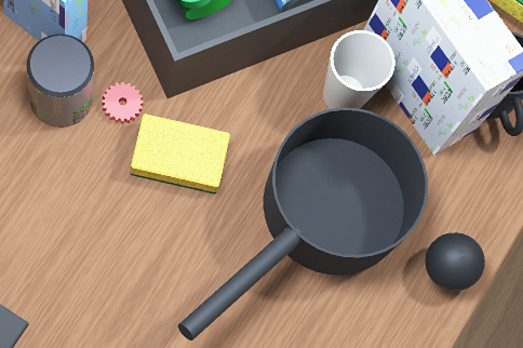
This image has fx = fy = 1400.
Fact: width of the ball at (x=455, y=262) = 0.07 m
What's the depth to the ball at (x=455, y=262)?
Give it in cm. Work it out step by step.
True span ≈ 7.0 cm (given)
Edges: (425, 261), (484, 261)
Span in pixels = 484 - 425 = 59 px
Distance = focal length * true span / span in pixels = 1400 * 7.0 / 59 = 166.1 cm
